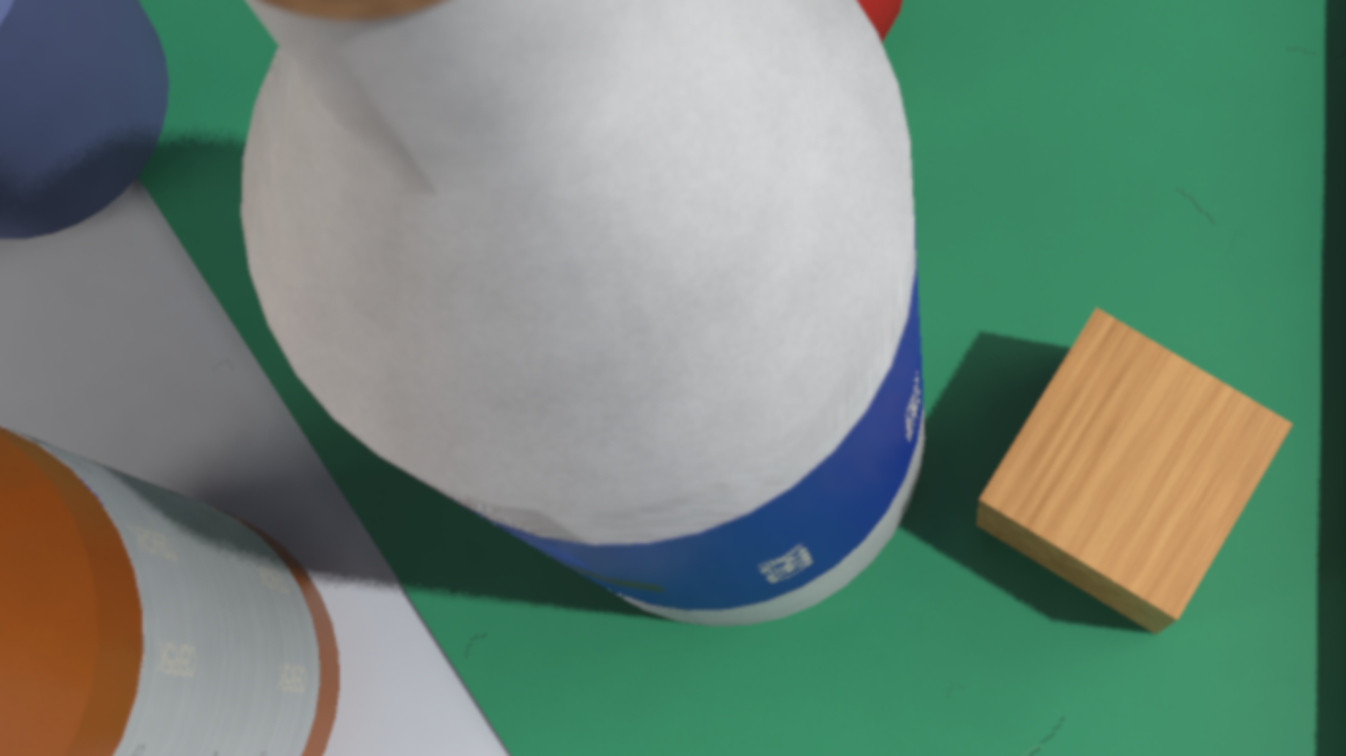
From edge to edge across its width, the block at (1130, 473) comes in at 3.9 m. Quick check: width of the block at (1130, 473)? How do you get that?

3.9 m can't be right, so I'll go by the picture.
Depth ≈ 40.0 cm
Edges: (1032, 414), (1227, 530)
Size in the image = √((1227 - 1032)² + (530 - 414)²) = 227 px
Focal length ≈ 2300 px
Physical size = depth × size in the image / focal length = 40.0 × 227 / 2300 = 3.9 cm
